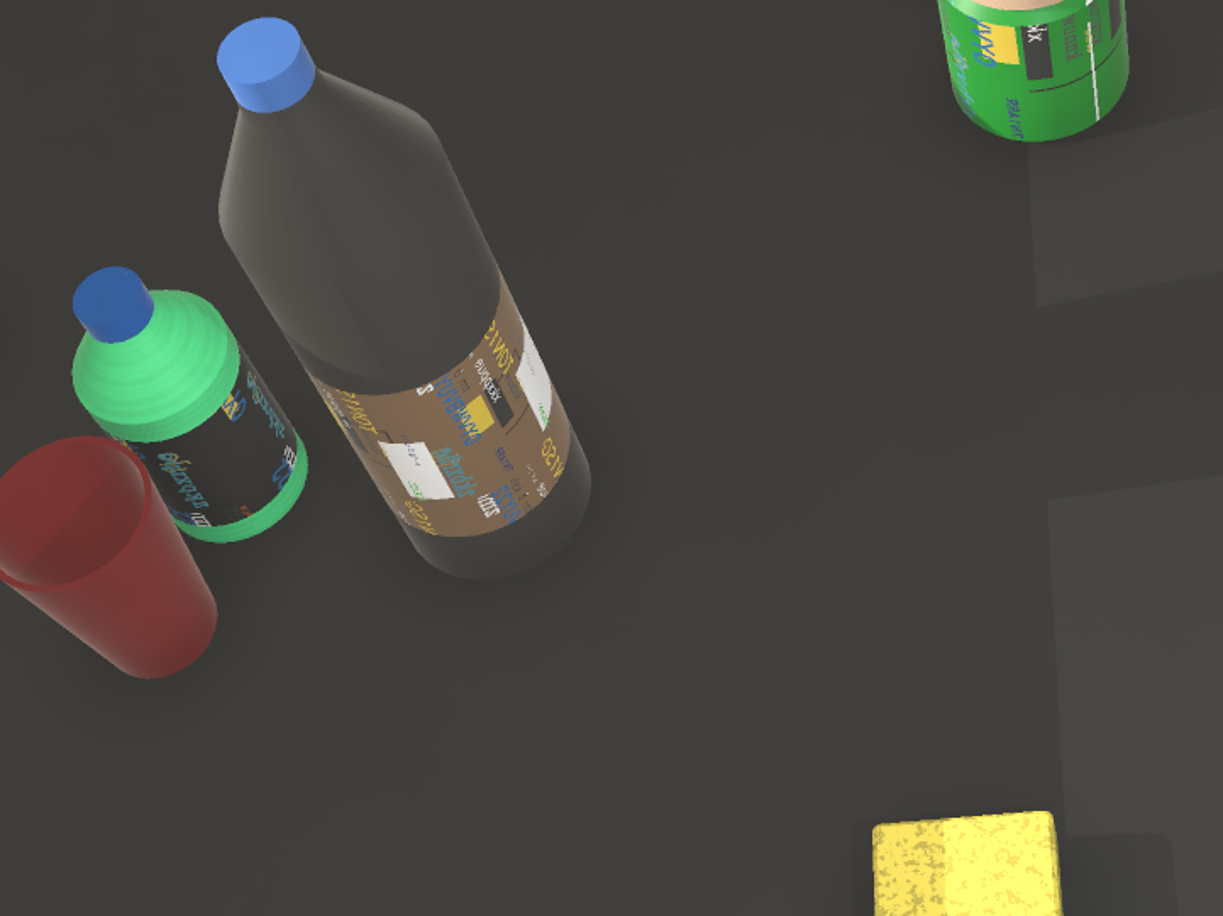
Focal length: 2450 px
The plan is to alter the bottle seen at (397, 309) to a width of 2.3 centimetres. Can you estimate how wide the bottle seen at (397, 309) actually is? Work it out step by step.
Depth ≈ 95.0 cm
Edges: (294, 352), (484, 237)
Size in pixels = √((484 − 294)² + (352 − 237)²) = 222 px
Physical size = depth × size in pixels / focal length = 95.0 × 222 / 2450 = 8.6 cm
